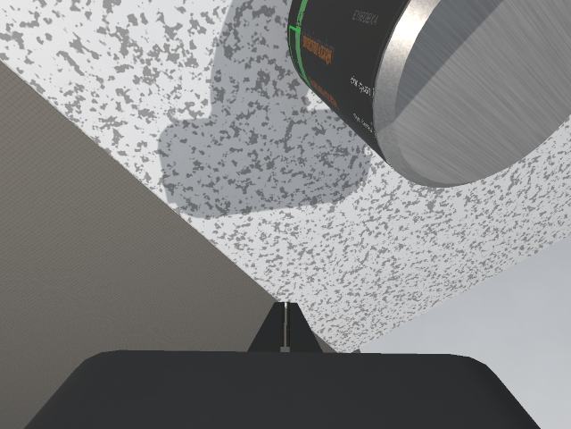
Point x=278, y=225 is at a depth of 24.6 centimeters.
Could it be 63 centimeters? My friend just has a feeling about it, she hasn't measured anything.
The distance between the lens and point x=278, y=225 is 24.6 centimeters.
